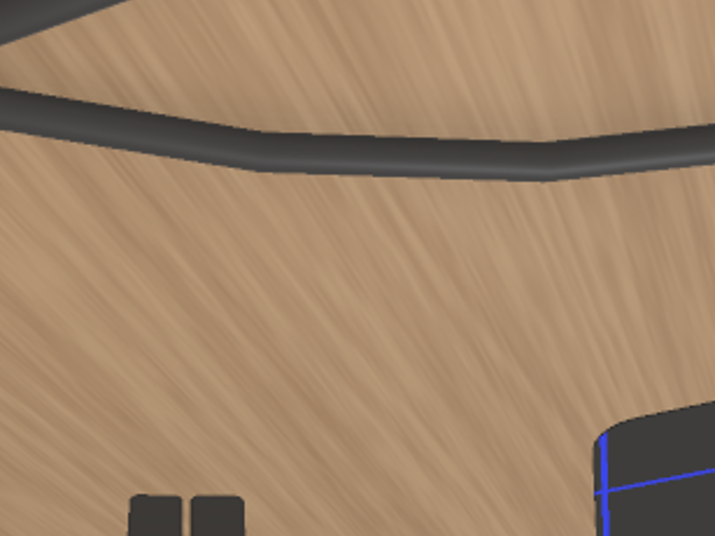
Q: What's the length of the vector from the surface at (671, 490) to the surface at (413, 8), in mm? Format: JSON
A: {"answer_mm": 147}
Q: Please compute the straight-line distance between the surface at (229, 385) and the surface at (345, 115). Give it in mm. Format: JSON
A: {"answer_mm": 65}
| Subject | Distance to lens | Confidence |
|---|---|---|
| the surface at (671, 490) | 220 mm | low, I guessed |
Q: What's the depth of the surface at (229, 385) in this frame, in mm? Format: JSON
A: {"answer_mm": 179}
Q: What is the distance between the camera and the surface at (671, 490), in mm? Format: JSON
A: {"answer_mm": 227}
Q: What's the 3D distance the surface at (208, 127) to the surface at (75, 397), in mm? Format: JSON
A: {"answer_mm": 72}
